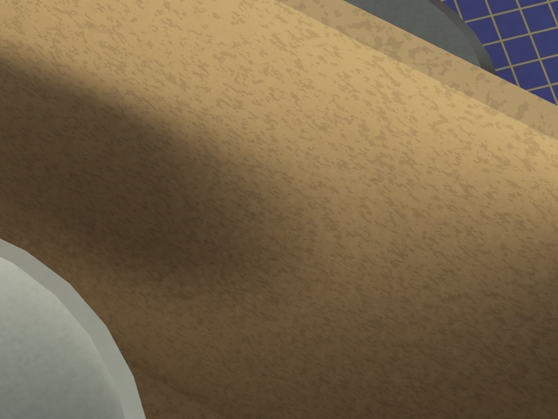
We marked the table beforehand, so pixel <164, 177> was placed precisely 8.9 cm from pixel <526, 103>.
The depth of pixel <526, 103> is 21.2 cm.
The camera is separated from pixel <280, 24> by 22.2 cm.
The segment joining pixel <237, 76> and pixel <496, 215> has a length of 4 cm.
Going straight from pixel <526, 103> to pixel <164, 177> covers 8.9 cm.
